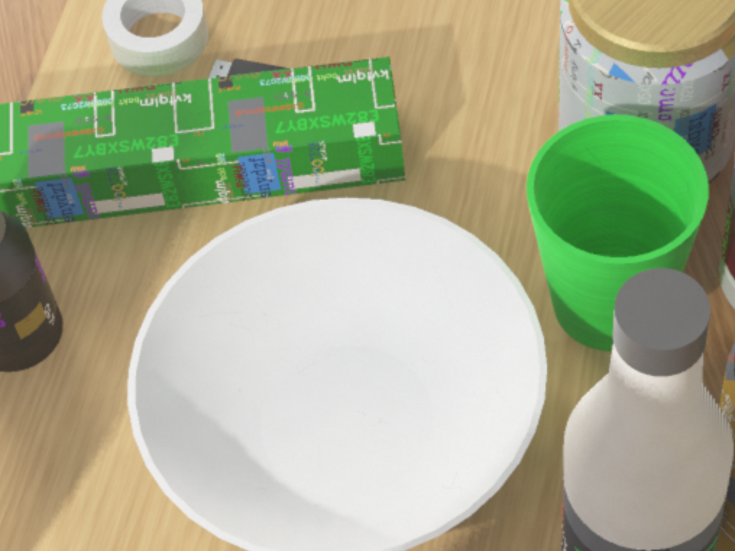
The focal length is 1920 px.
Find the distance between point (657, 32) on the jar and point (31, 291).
290 mm
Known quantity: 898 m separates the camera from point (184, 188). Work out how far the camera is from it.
About 898 mm, going by the photo. Is 898 m a typo?
